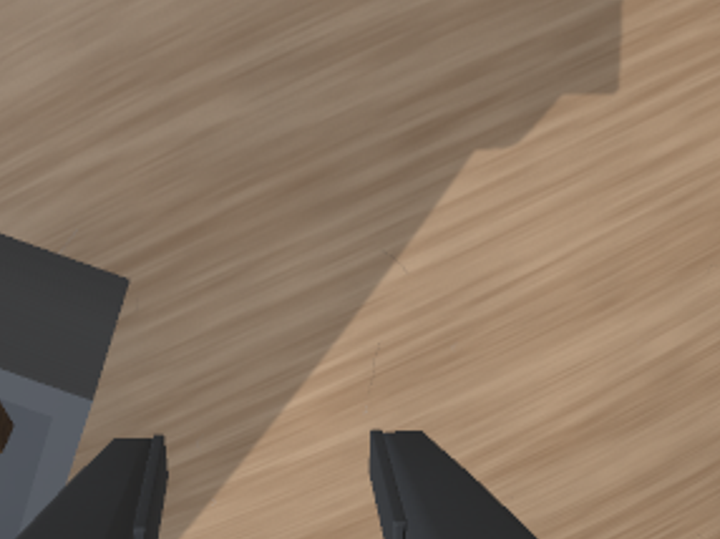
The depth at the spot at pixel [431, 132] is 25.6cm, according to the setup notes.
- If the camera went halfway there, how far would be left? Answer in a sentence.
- That comes to 12.8cm.
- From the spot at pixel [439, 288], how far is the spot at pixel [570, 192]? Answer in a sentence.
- I get 5.7cm.
